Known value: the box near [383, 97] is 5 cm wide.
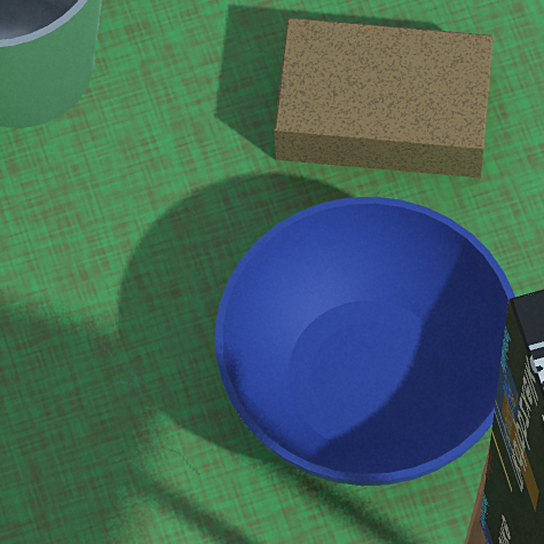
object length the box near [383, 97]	7.3 cm
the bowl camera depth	102.1 cm
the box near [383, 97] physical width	5 cm
